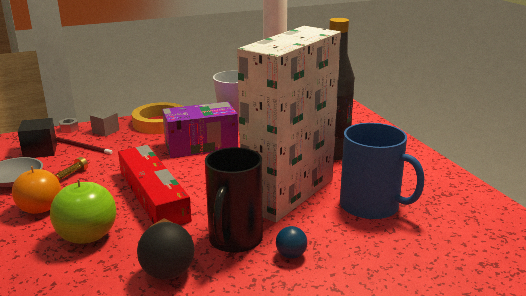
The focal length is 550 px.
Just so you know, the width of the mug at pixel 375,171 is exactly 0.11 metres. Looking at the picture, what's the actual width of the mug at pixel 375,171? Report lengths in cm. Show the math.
Real span ≈ 11.0 cm (your figure)
So the width is 11.0 cm.
